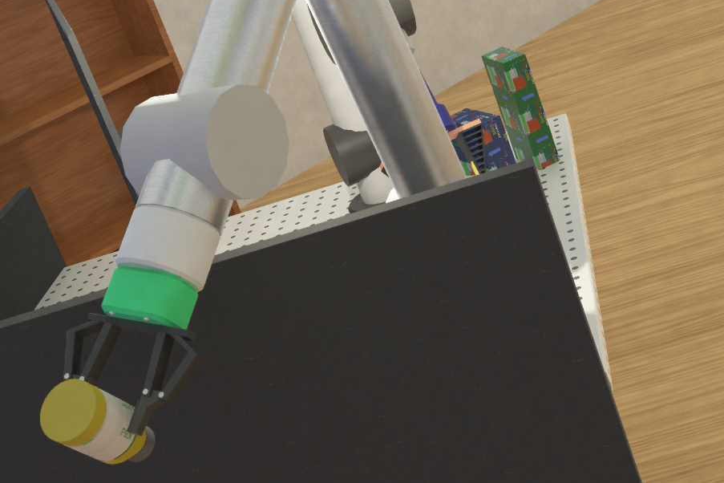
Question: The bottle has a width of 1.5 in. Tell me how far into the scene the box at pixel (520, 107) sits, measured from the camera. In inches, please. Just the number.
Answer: 63

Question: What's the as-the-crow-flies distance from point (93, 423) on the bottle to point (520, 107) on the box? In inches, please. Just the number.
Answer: 33.3

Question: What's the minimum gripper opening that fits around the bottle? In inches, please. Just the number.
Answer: 1.5

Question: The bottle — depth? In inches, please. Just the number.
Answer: 32.5

